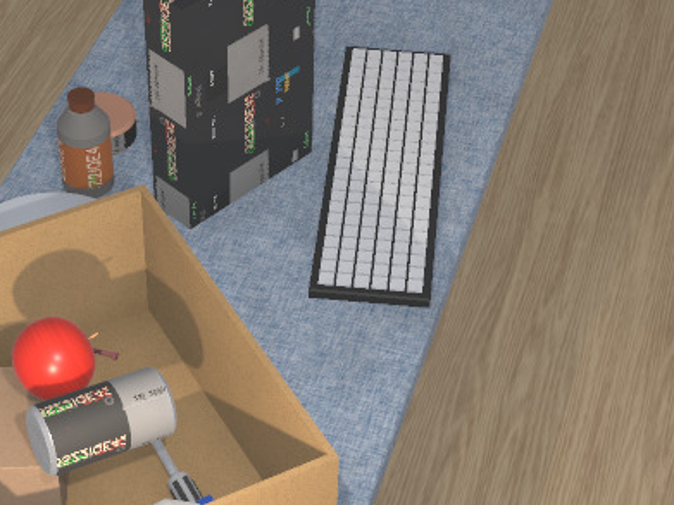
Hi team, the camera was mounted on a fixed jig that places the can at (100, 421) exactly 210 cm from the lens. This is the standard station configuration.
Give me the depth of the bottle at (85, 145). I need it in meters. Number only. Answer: 2.61
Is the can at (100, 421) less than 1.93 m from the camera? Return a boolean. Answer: false
